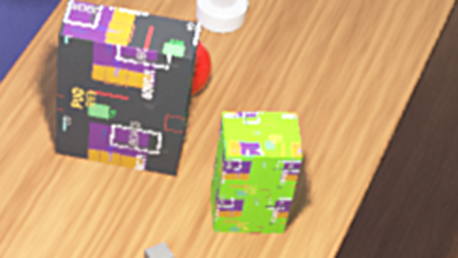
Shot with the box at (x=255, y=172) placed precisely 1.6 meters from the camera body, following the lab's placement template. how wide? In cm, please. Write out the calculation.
Distance = 160.0 cm, as given
Edge pixels: (214, 172), (298, 172)
Size in pixels = 298 - 214 = 84 px
Focal length ≈ 1340 px
True size = distance * size in pixels / focal length = 160.0 * 84 / 1340 = 10.0 cm
